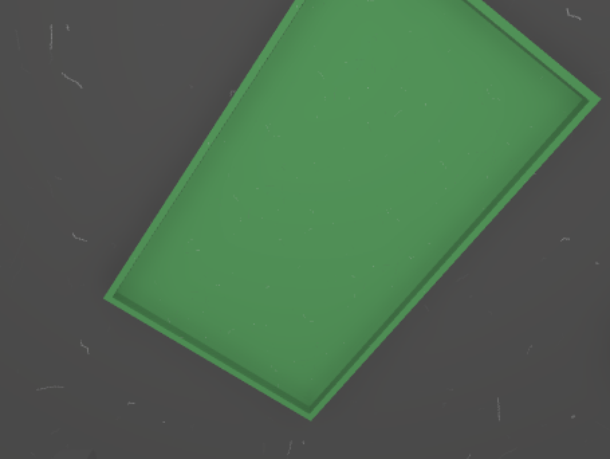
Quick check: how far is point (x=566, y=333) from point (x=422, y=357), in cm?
10.9 centimetres.
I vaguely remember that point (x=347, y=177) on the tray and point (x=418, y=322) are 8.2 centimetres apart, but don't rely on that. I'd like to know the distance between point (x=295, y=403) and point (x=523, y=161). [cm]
24.8 centimetres.
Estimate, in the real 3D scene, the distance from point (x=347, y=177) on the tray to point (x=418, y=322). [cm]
12.8 centimetres.
